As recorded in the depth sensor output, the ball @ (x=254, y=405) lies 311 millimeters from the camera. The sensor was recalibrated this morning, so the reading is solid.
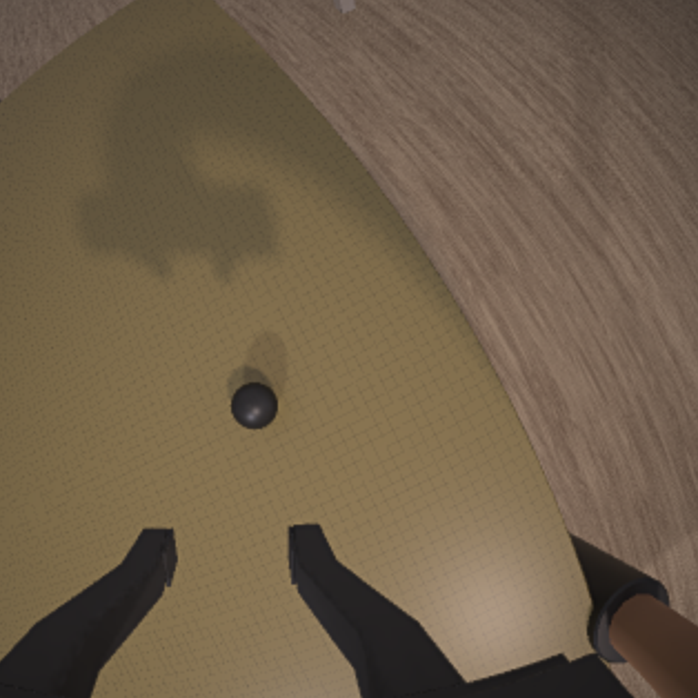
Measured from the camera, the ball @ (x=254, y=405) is 311 millimeters away.
